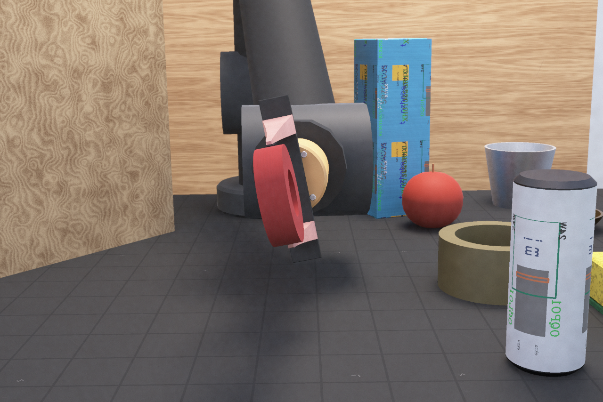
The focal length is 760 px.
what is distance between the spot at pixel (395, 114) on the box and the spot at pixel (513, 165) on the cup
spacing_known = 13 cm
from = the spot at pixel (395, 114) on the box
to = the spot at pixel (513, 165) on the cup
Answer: 13 cm
